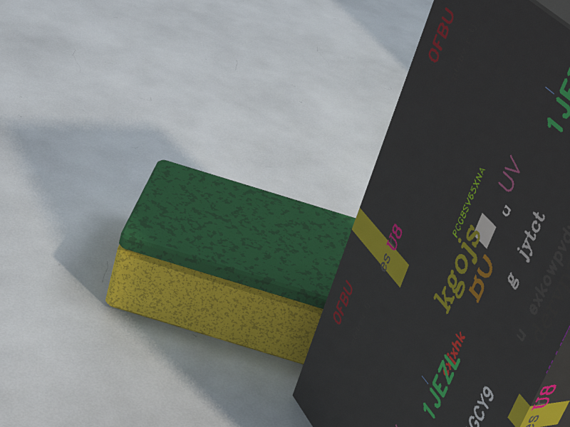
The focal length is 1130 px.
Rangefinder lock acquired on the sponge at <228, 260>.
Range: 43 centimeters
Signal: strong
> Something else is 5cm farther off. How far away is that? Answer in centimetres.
48cm
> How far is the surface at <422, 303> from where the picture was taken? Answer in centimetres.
around 35.5cm
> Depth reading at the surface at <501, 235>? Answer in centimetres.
around 32.2cm
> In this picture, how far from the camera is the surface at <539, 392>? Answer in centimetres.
around 31.1cm
